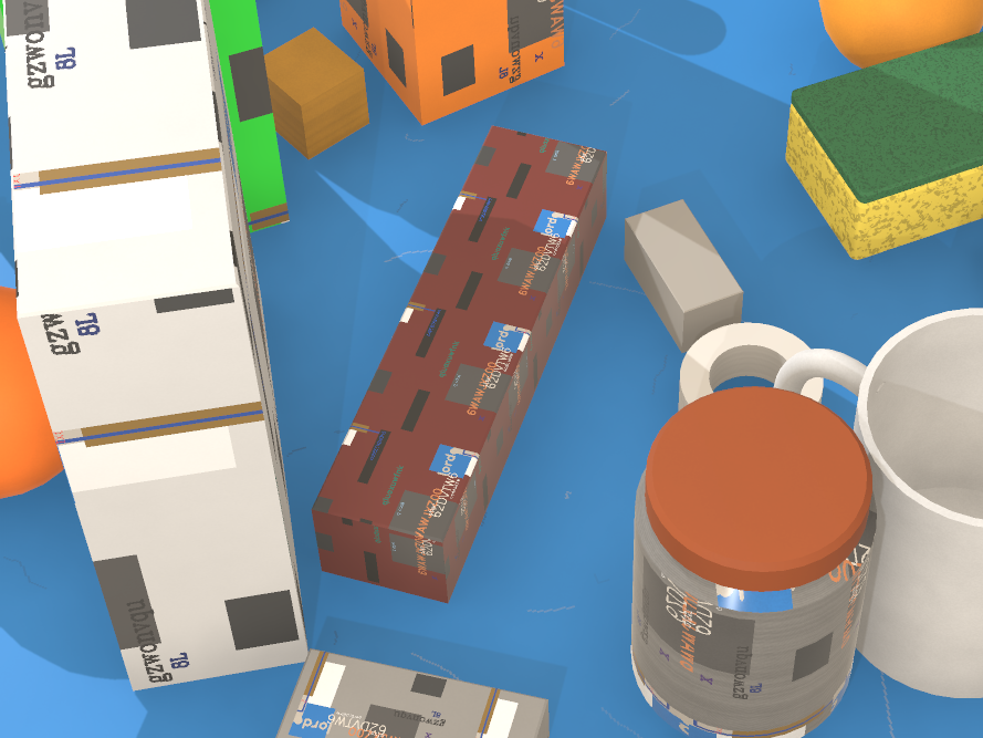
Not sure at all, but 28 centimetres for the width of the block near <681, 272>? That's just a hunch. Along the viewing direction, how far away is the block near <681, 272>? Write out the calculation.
Physical size: about 3.2 cm
Edges: (646, 293), (715, 250)
Size in the image = sqrt((715 - 646)^2 + (293 - 250)^2) = 81 px
Focal length: about 2250 px
Distance = focal length * physical size / size in the image = 2250 * 3.2 / 81 = 88.9 cm
